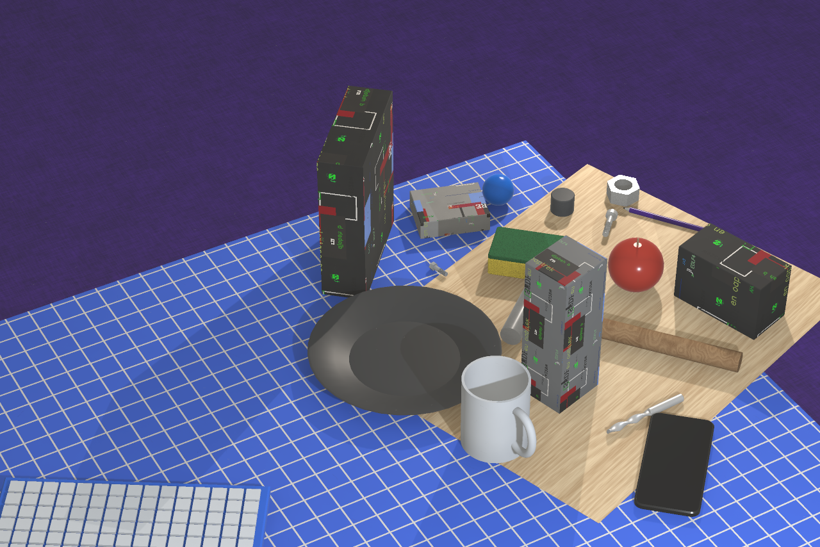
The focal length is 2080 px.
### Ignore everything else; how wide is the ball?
~0.04 m

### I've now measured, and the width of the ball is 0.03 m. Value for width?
0.03 m

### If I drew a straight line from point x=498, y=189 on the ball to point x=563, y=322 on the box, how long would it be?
~0.3 m

